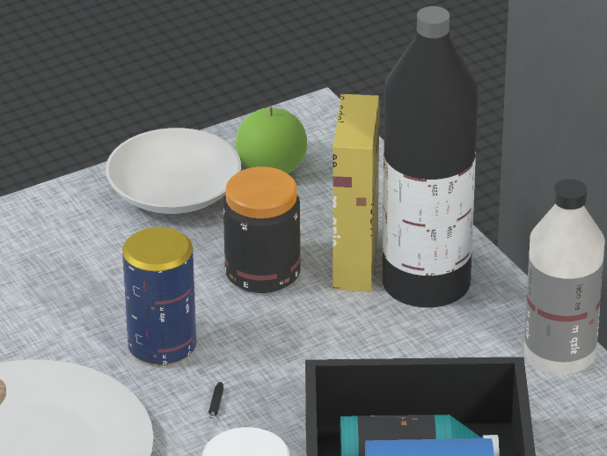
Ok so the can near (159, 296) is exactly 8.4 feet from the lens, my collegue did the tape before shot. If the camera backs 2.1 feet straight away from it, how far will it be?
10.5 feet

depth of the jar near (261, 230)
8.7 feet

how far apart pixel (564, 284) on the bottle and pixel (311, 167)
1.4 feet

